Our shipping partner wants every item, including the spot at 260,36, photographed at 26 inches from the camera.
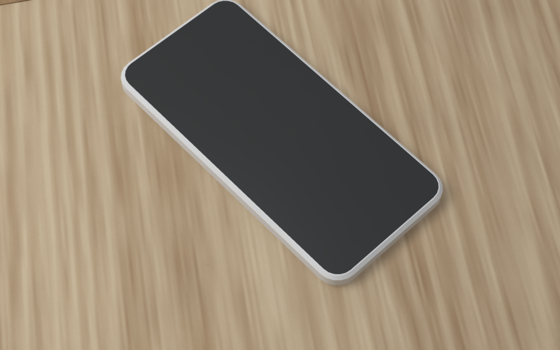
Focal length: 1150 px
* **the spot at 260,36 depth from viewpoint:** 21.3 inches.
